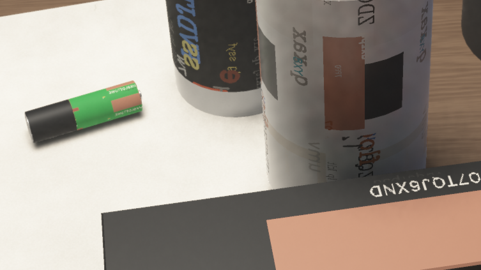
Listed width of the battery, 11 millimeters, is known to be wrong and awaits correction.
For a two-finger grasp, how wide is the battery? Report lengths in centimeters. ~1.4 cm
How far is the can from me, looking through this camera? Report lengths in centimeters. ~44.2 cm
